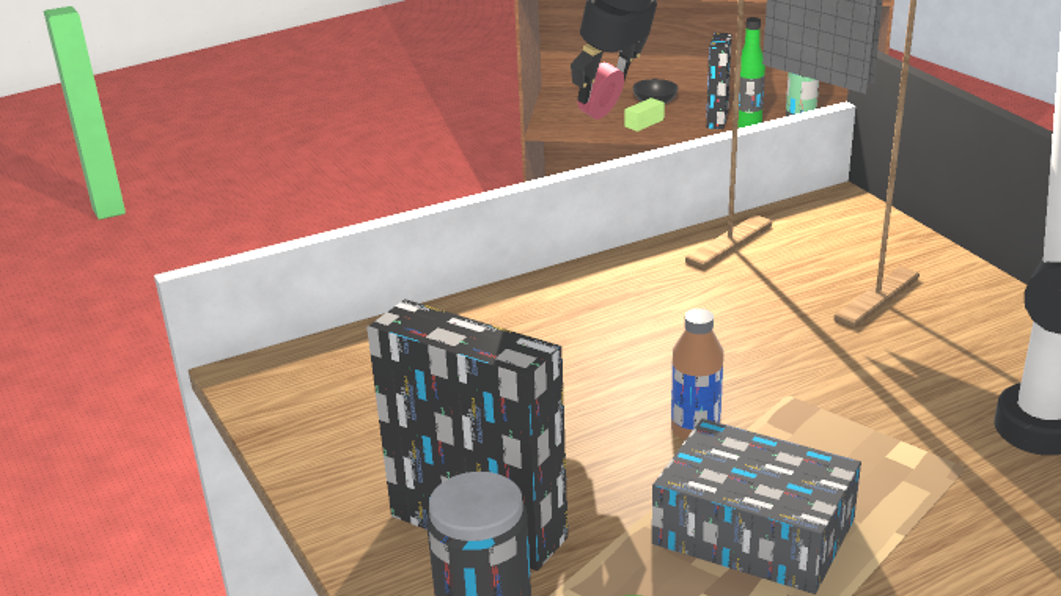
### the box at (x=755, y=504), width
Something like 18.6 centimetres.

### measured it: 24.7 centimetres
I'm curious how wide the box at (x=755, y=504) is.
24.7 centimetres wide.

